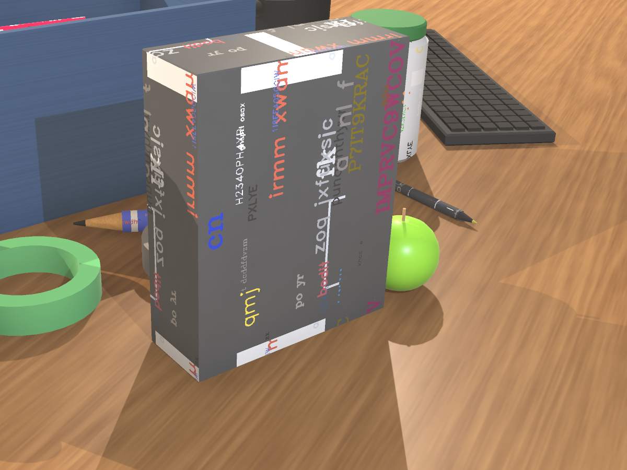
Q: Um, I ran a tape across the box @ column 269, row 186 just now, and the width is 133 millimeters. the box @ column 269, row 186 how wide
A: 133 millimeters
